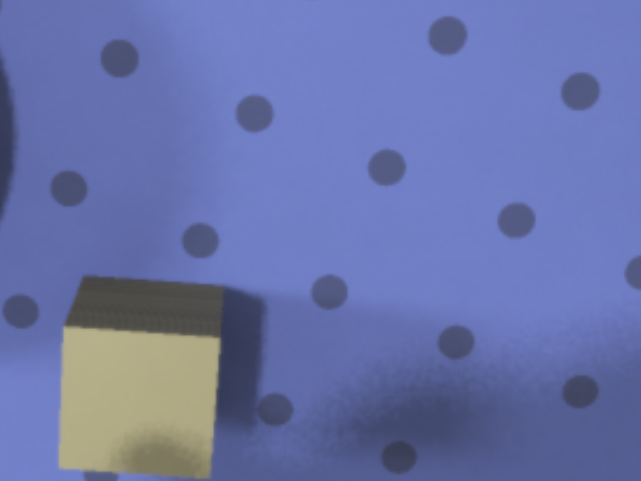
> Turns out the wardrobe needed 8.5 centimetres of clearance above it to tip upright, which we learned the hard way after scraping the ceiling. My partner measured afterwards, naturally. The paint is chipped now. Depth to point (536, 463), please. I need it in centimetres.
29.7 centimetres
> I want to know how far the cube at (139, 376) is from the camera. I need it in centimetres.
25.4 centimetres
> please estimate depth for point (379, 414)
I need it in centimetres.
29.2 centimetres
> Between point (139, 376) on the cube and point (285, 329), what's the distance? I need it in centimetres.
4.2 centimetres
